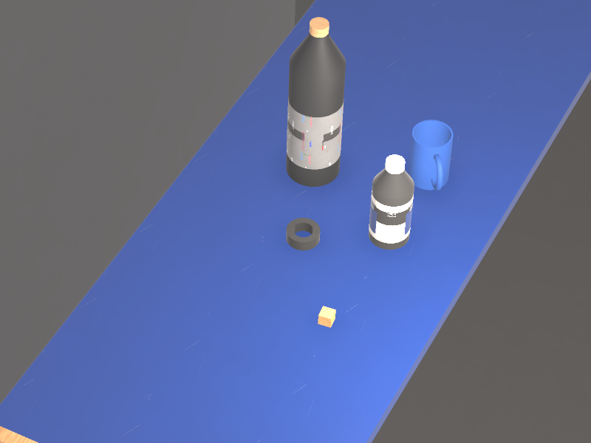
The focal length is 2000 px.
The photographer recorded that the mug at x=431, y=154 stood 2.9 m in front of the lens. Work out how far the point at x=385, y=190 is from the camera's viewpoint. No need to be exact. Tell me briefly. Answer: 2.8 m.
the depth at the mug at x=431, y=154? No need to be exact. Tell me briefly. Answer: 2.9 m from the camera.
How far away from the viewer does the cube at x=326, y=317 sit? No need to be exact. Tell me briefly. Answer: That's 2.8 m.
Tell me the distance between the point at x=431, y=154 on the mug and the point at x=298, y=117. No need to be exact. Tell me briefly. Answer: It comes to 0.2 m.
